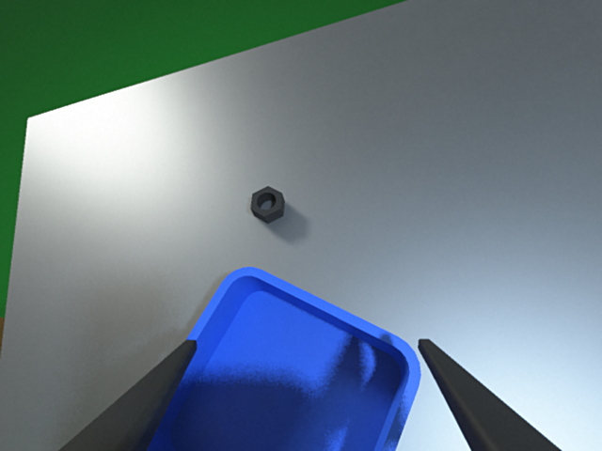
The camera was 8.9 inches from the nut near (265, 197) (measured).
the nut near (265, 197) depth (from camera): 8.9 inches
